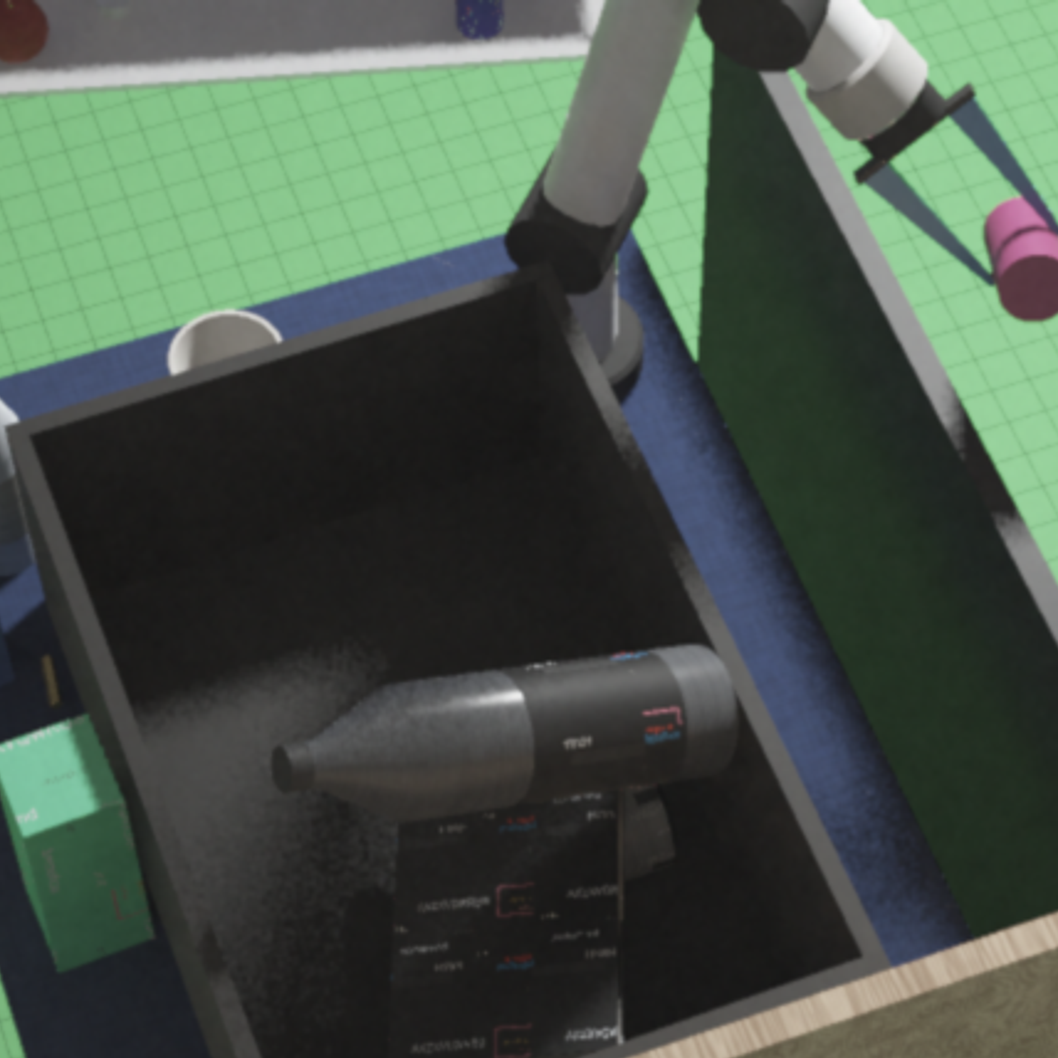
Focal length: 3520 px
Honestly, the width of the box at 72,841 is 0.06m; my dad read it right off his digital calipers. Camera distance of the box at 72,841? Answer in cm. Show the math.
Actual size ~ 6.0 cm (from the question)
Endpoints: (18, 859), (129, 827)
Size in the image = sqrt((129 - 18)**2 + (859 - 827)**2) = 116 px
Distance from the camera = focal length * actual size / size in the image = 3520 * 6.0 / 116 = 182.1 cm
